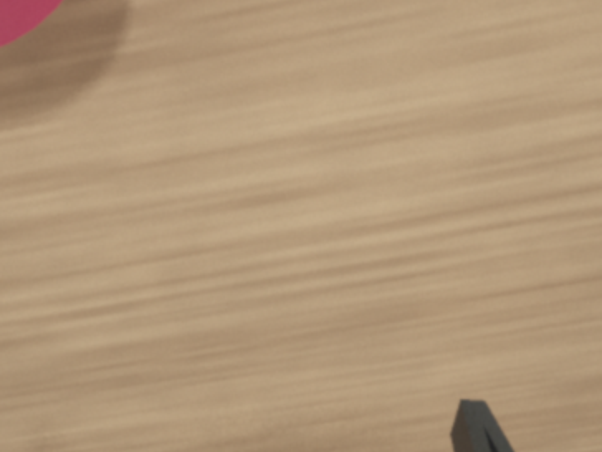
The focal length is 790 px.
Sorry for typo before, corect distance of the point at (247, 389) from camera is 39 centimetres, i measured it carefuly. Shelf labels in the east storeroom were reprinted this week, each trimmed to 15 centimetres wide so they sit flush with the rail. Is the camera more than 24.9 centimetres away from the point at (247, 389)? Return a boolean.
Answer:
true
